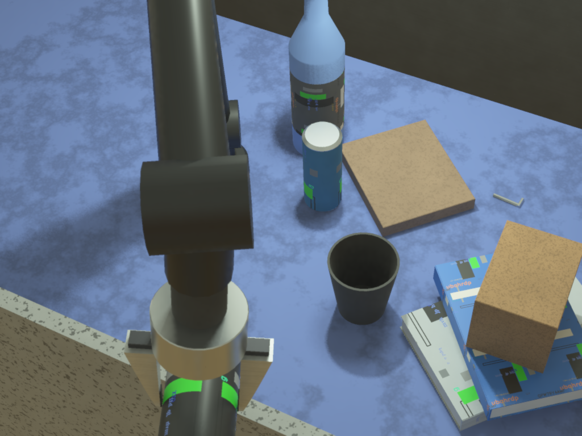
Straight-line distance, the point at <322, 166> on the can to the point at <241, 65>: 347 mm.
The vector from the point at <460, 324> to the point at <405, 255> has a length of 164 mm.
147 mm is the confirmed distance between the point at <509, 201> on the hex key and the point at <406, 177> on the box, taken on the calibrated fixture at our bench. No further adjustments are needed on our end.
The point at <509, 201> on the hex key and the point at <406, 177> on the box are 147 mm apart.
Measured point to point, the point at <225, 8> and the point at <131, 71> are 587 mm apart.
